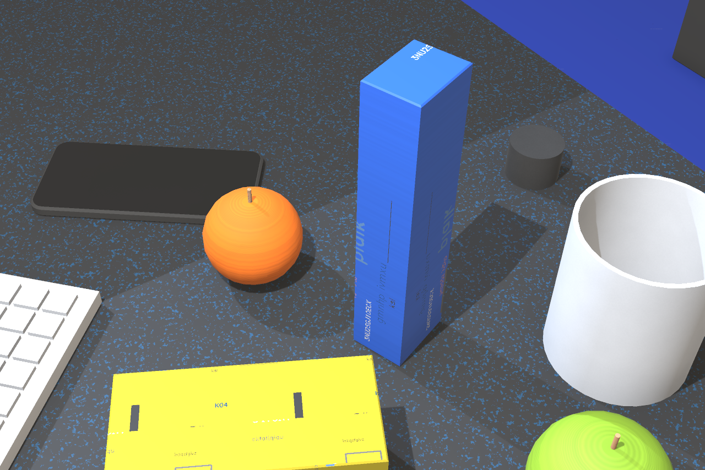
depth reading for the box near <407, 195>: 18 inches.
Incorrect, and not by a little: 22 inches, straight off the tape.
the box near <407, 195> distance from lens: 22 inches.
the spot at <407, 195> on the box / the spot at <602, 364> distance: 7 inches.
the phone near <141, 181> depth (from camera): 31 inches.
